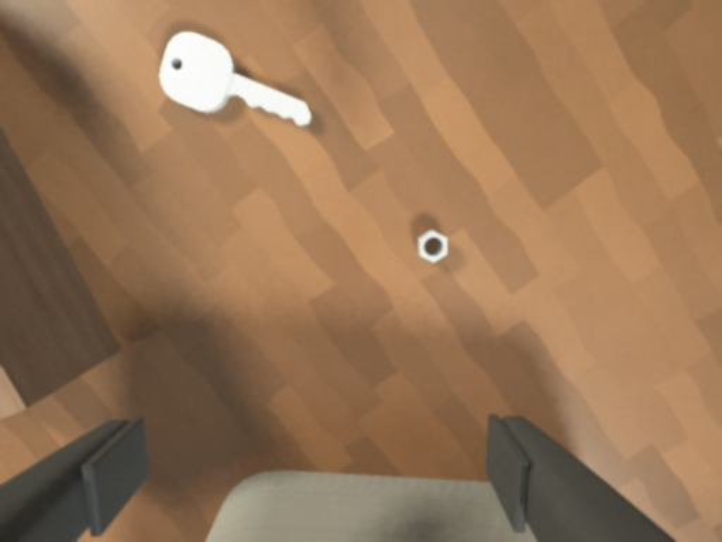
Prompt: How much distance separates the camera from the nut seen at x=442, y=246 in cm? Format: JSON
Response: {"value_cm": 13.9}

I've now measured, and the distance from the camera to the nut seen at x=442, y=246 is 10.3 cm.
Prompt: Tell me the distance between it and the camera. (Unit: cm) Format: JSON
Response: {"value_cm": 10.3}

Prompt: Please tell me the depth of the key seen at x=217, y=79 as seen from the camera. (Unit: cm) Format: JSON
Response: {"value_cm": 9.5}

